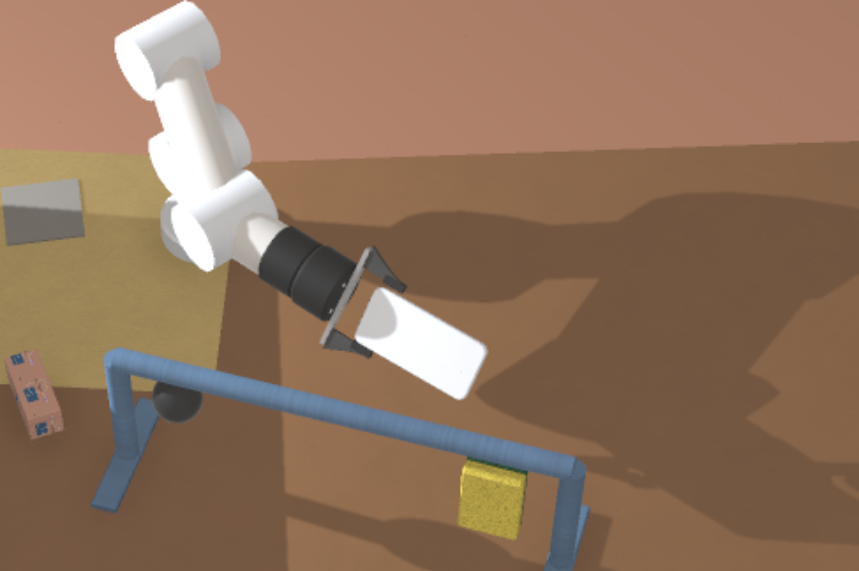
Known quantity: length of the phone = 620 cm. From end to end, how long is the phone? Roughly 14 cm. The 620 cm figure must have the wrong number or unit.
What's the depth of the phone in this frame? 247 cm
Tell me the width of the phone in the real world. 7 cm
